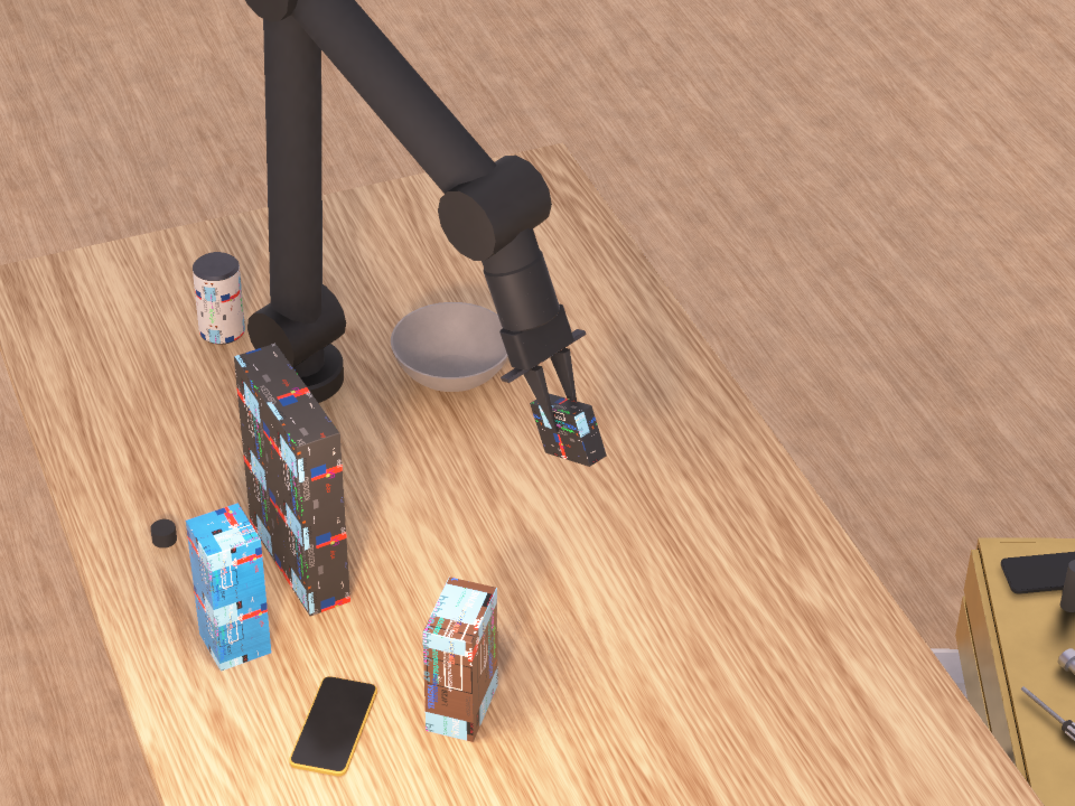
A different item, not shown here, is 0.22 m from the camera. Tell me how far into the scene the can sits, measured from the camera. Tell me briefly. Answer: 3.23 m, roughly.
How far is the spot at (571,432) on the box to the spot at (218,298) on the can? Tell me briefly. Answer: 0.66 m
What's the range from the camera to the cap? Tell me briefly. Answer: Roughly 2.95 m.
